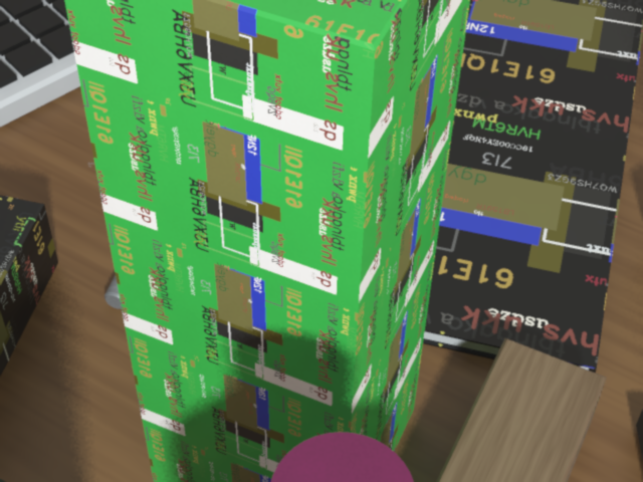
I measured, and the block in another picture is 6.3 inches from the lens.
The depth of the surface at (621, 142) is 21 inches.
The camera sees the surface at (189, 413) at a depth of 14.8 inches.
